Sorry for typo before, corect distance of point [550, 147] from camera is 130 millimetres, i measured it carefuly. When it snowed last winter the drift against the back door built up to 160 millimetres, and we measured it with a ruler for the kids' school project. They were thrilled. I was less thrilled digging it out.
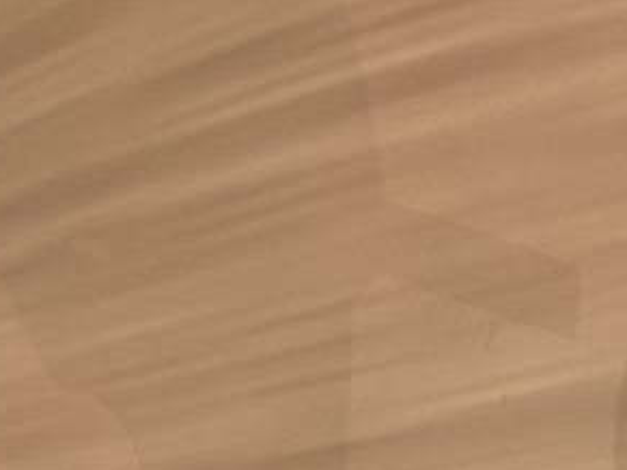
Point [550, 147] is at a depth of 130 millimetres.
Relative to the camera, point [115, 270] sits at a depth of 148 millimetres.
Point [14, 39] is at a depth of 144 millimetres.
